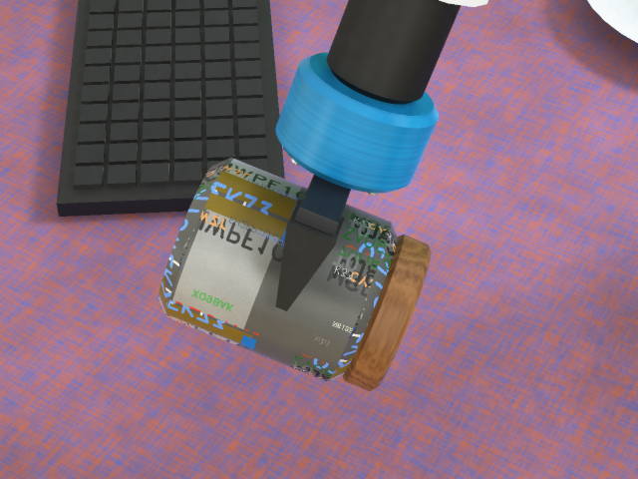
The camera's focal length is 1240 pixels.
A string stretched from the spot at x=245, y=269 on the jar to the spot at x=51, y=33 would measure 40.8cm.
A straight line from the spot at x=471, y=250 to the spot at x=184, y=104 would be 19.9cm long.
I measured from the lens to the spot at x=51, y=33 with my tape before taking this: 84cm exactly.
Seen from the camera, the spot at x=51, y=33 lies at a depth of 84cm.
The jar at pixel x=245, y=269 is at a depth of 49.1cm.
